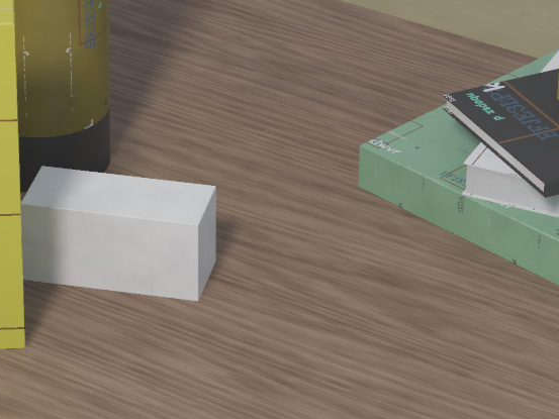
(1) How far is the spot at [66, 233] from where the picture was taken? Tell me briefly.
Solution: Looks like 179 centimetres.
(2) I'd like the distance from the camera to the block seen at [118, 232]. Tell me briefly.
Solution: The block seen at [118, 232] sits about 178 centimetres away.
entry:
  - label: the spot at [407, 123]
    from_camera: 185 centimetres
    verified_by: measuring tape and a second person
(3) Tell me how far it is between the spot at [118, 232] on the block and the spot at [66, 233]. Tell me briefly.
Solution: I get 3 centimetres.
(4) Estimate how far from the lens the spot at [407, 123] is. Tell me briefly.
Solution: That's 185 centimetres.
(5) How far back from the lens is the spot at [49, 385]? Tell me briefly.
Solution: It's 165 centimetres away.
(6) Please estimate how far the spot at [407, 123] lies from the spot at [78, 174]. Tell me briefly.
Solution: I get 22 centimetres.
